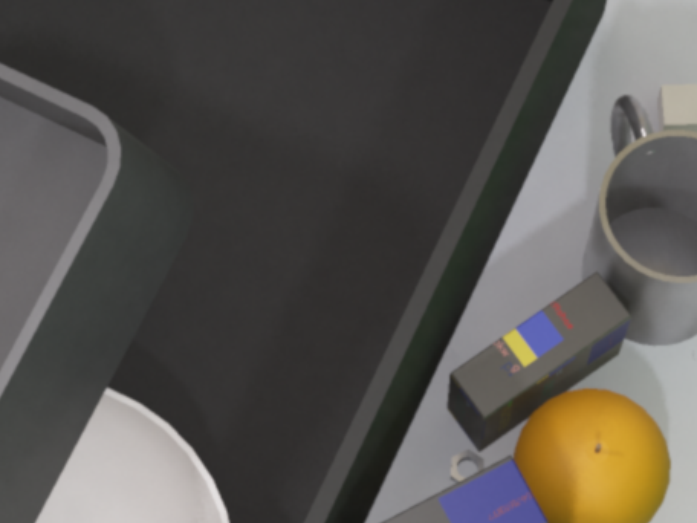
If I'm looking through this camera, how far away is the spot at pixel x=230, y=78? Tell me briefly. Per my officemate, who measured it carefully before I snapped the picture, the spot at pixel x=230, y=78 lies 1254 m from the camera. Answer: That 1254 m doesn't fit this picture. I'd estimate 1254 mm.
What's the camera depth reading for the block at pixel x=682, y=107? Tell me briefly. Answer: Maybe 1224 mm.
